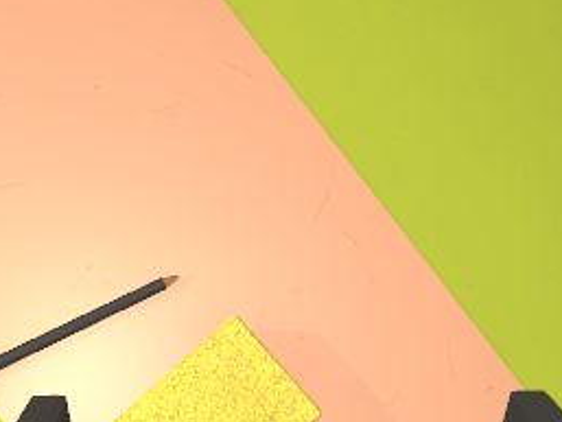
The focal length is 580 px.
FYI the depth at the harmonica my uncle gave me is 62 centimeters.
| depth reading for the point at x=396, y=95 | 40 centimeters |
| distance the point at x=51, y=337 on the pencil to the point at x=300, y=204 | 16 centimeters |
